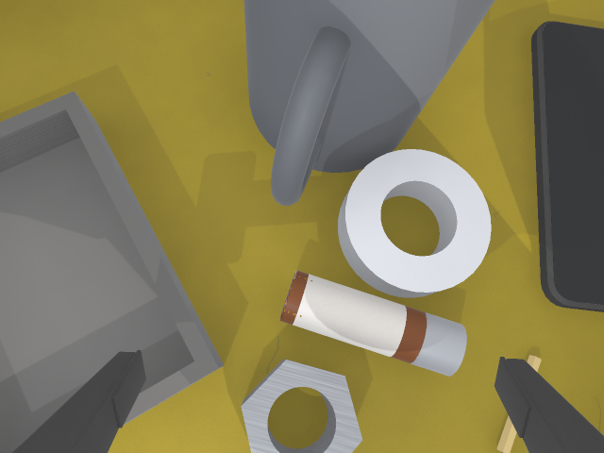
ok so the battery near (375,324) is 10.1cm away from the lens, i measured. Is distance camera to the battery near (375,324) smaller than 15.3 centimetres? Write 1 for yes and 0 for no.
1
